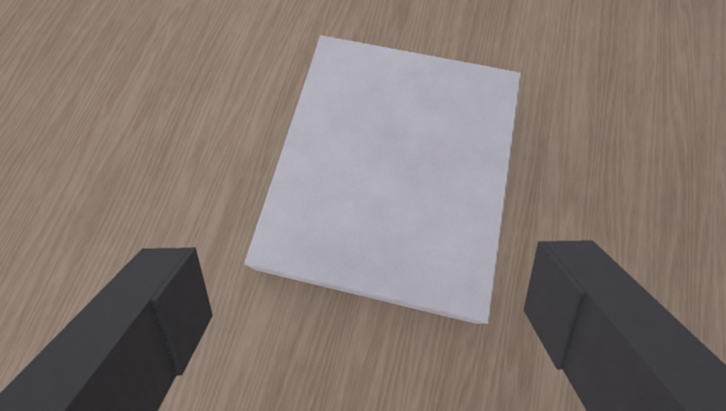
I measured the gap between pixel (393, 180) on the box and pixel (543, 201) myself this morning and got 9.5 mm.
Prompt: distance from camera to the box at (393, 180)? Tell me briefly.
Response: The depth is 20.6 cm.

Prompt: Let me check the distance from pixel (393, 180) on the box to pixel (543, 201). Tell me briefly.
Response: It looks closer to 9.5 cm, so I'd double-check that 9.5 mm.

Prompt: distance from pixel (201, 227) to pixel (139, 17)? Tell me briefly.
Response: I'd say 17 cm.

